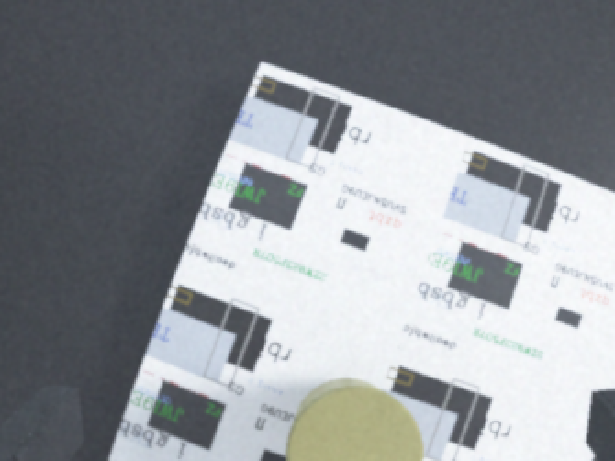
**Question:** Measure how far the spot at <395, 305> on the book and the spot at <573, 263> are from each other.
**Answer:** About 7 cm

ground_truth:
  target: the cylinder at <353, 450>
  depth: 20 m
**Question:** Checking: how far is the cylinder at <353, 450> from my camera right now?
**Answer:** Roughly 20 cm. The 20 m figure must have the wrong number or unit.

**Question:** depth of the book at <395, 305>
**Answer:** About 26 cm

